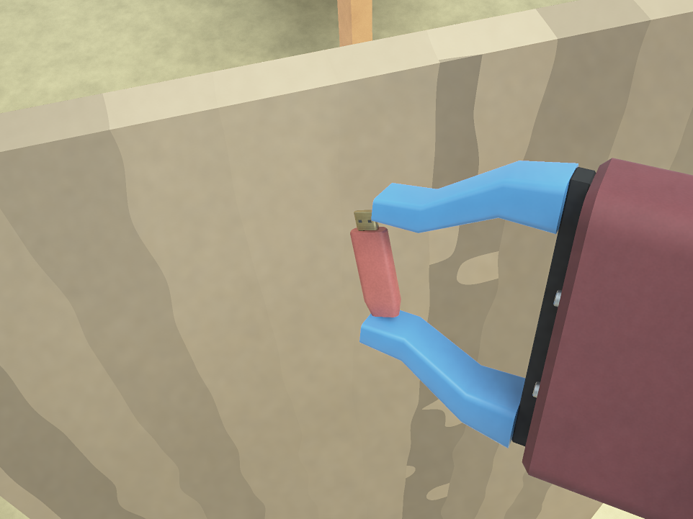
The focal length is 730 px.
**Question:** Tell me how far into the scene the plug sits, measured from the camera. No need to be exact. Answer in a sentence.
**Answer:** Seen from the camera, the plug lies at a depth of 0.26 metres.

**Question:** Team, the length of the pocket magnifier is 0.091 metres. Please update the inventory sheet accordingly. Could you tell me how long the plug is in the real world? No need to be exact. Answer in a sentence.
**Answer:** The span of the plug along its longest direction is 0.04 metres.

